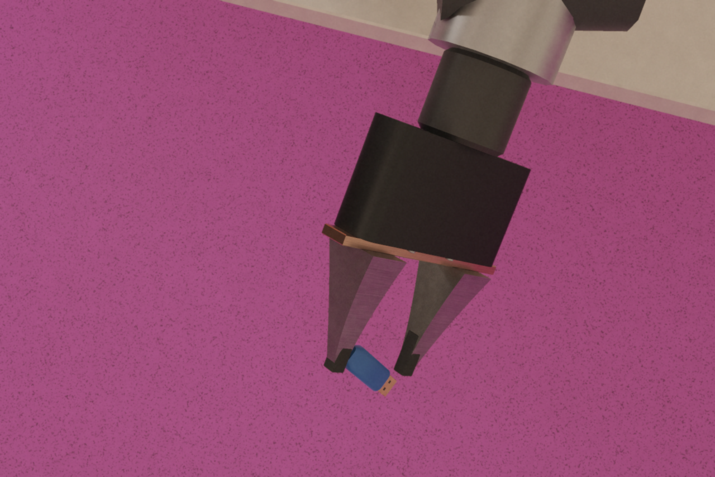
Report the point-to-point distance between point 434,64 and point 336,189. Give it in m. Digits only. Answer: 0.31
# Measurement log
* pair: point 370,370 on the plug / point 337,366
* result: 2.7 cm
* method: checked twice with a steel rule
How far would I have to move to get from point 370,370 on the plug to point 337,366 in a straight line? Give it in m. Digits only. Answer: 0.027
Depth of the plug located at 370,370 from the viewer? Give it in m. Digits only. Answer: 0.493
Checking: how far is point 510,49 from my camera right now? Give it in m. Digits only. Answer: 0.435
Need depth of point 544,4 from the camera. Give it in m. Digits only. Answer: 0.434
